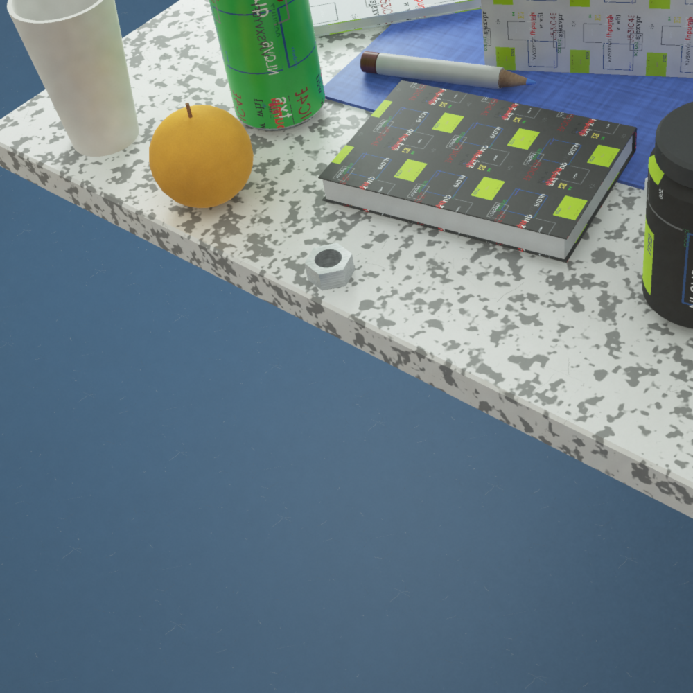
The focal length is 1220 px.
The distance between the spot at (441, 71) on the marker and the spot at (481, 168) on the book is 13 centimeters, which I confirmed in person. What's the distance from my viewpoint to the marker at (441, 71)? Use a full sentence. Relative to the camera, the marker at (441, 71) sits at a depth of 87.6 centimeters.
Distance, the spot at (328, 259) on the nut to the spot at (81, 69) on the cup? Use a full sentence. The Euclidean distance from the spot at (328, 259) on the nut to the spot at (81, 69) on the cup measures 22.3 centimeters.
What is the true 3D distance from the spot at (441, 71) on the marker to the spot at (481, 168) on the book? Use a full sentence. The spot at (441, 71) on the marker and the spot at (481, 168) on the book are 13 centimeters apart.
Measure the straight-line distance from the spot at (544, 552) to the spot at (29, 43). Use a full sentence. Between the spot at (544, 552) and the spot at (29, 43), the distance is 84.1 centimeters.
